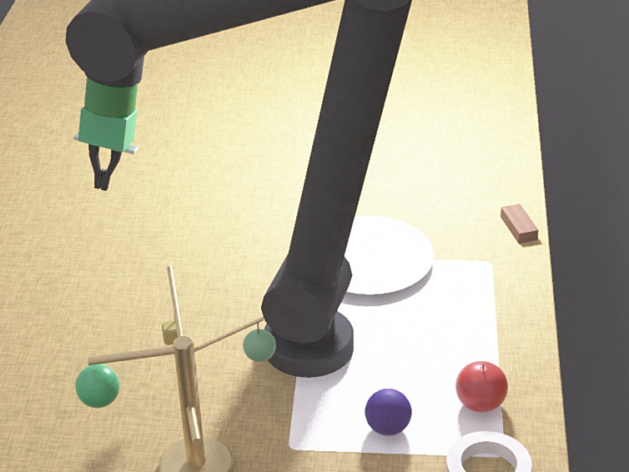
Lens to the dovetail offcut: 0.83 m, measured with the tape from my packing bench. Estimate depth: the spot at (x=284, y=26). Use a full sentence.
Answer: Along the camera's viewing axis, the spot at (x=284, y=26) is 2.82 m out.
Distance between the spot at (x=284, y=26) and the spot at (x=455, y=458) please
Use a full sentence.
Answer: The straight-line distance between the spot at (x=284, y=26) and the spot at (x=455, y=458) is 1.35 m.
